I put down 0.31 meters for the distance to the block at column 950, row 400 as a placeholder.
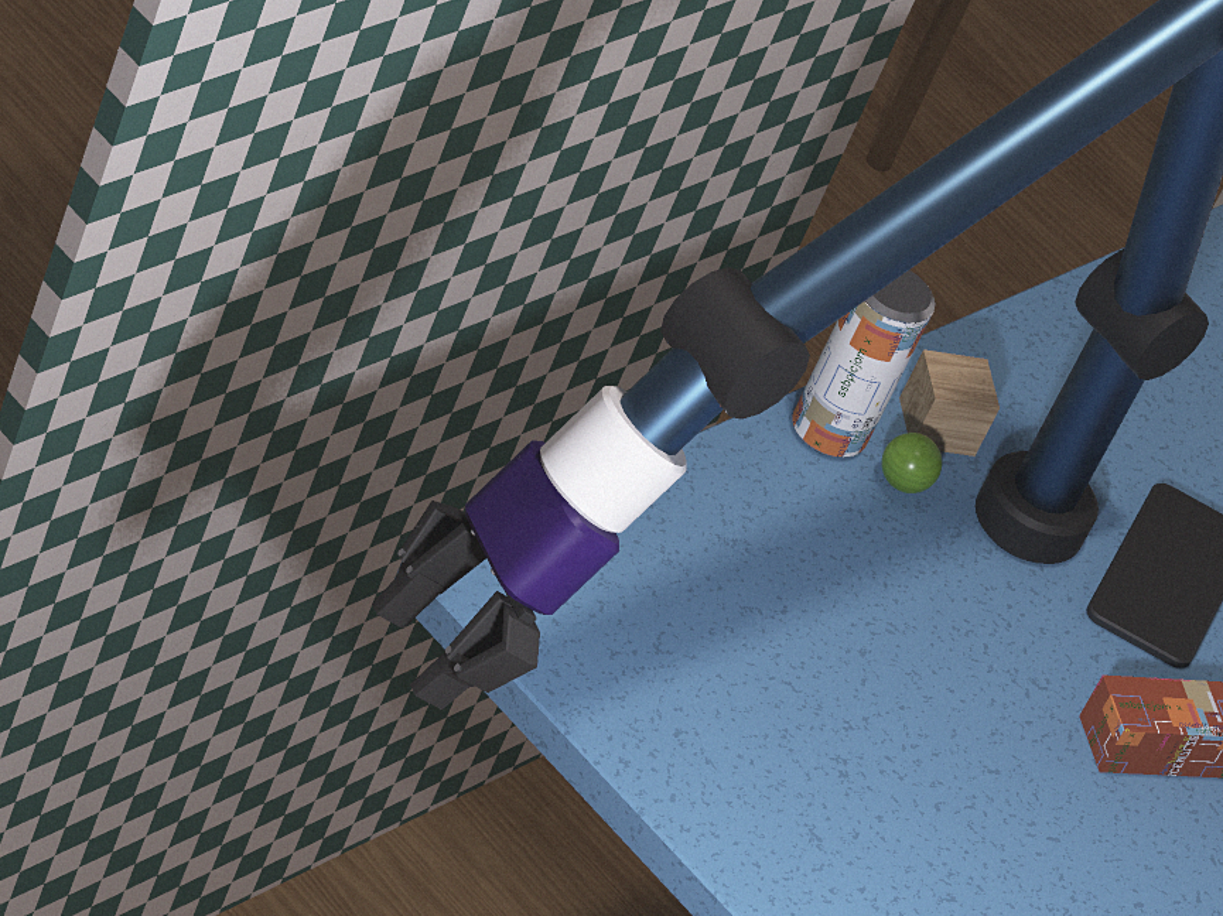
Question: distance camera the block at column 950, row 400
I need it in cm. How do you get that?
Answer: Physical size ≈ 6.3 cm
Endpoints: (909, 378), (993, 420)
Size in the image = sqrt((993 - 909)^2 + (420 - 378)^2) = 94 px
Focal length ≈ 4670 px
Distance from the camera = focal length * physical size / size in the image = 4670 * 6.3 / 94 = 313.0 cm
